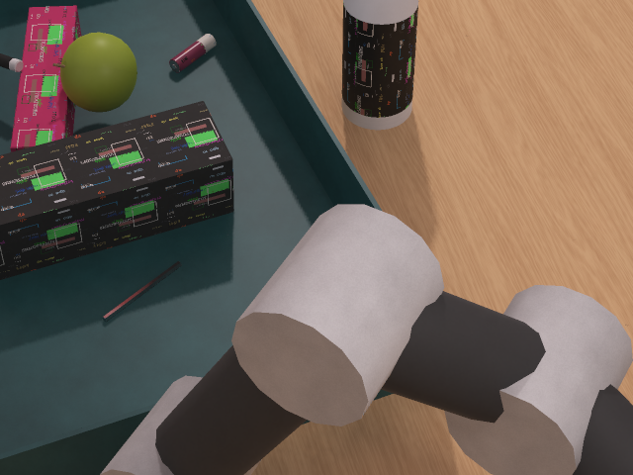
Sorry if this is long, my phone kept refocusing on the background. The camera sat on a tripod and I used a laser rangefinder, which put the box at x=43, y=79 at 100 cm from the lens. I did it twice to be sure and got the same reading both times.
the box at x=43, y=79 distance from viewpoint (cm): 100
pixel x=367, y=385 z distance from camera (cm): 51.9
